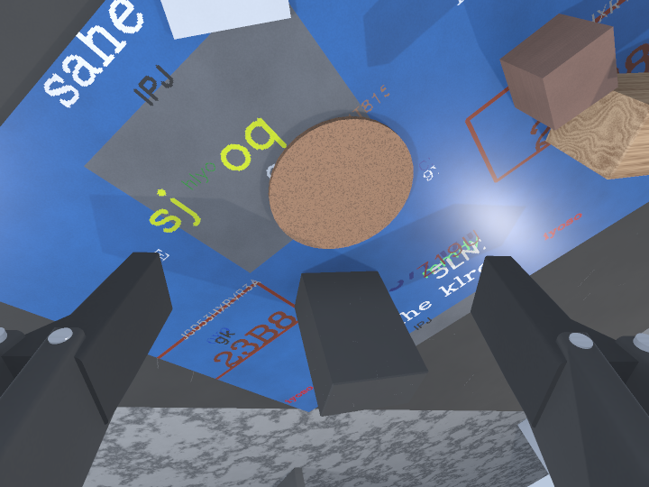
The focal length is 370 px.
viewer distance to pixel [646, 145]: 7.7 inches
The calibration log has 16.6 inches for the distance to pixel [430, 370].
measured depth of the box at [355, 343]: 8.9 inches
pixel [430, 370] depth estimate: 16.6 inches
